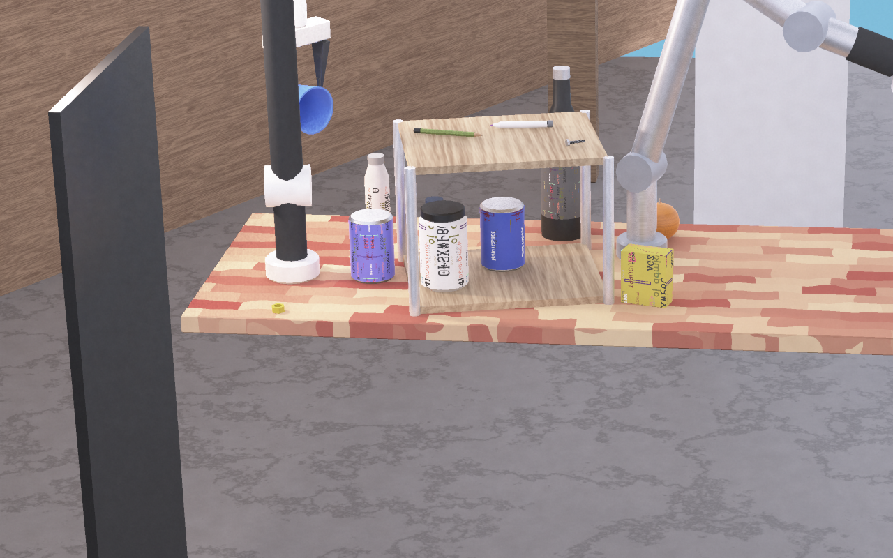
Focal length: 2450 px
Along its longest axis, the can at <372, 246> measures 12 centimeters.
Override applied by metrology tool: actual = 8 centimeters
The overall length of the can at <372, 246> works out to 8 centimeters.
